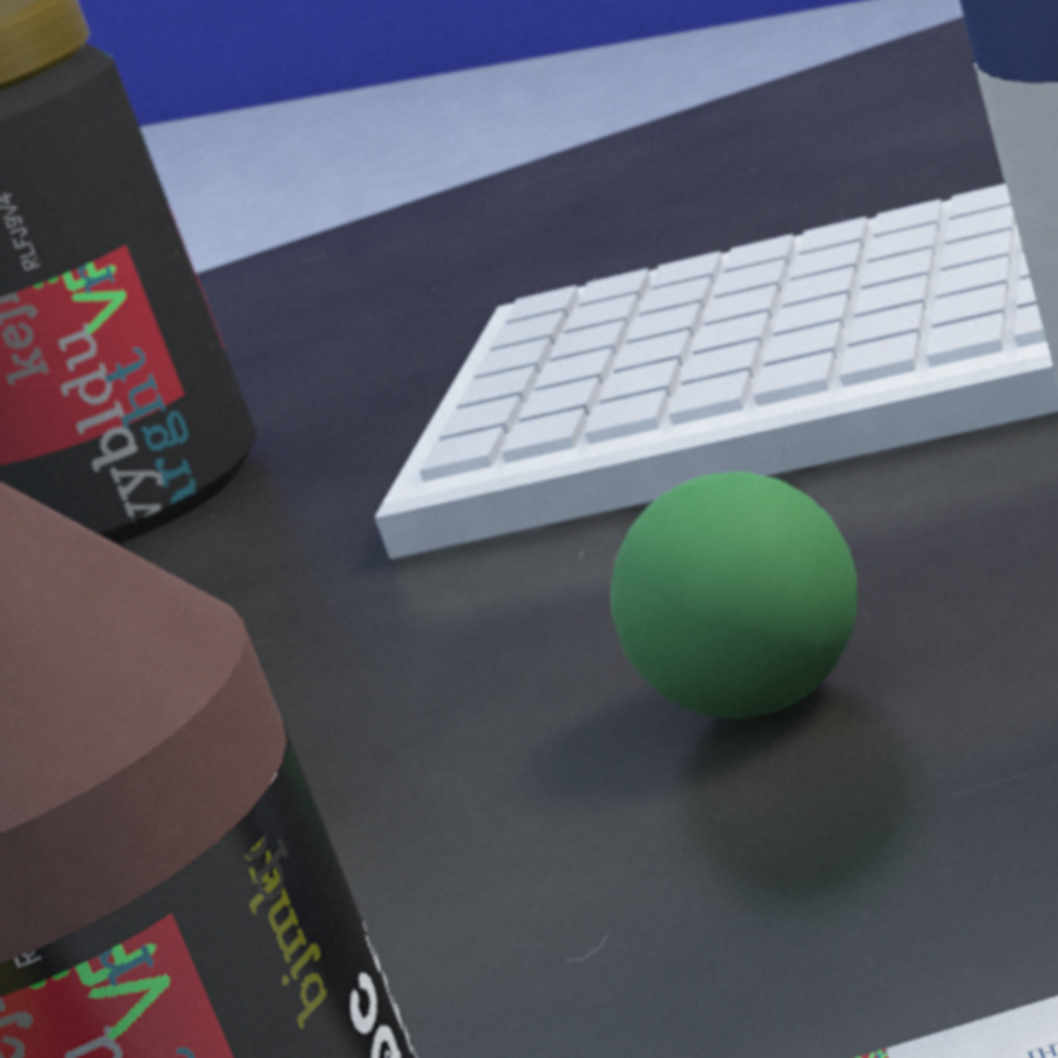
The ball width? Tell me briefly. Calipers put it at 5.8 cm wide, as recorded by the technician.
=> 5.8 cm wide.
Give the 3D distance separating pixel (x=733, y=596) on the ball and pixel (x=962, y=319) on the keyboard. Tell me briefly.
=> Straight line: 21.7 cm.
